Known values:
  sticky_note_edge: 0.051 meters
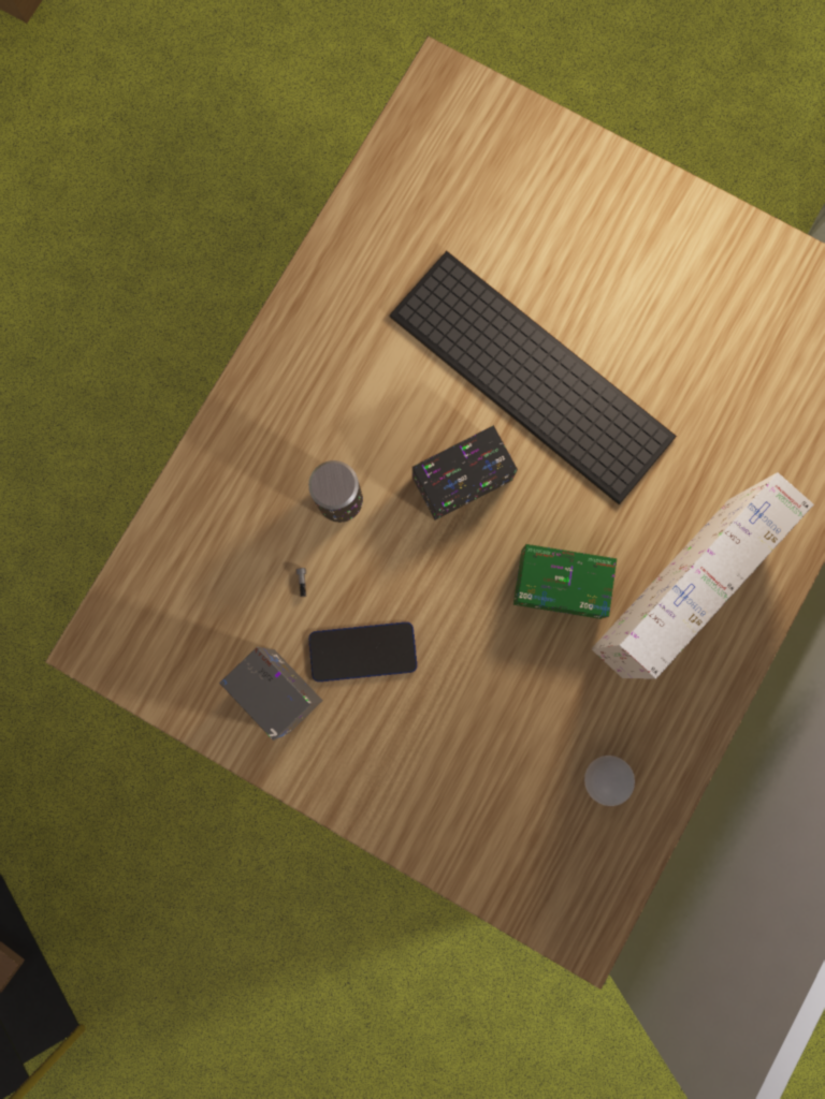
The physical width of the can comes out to 0.06 meters.
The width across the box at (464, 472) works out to 0.08 meters.
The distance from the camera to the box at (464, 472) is 1.34 meters.
